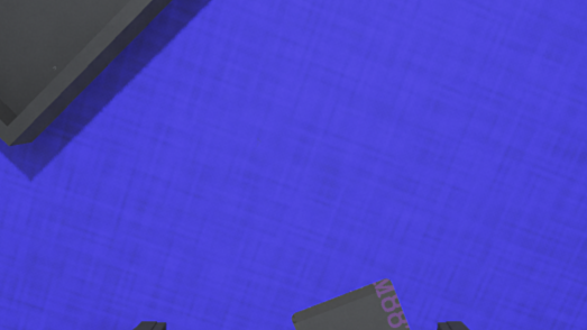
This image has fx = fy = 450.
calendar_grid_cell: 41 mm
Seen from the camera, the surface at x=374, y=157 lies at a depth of 211 mm.
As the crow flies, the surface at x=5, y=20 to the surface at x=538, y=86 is 242 mm.
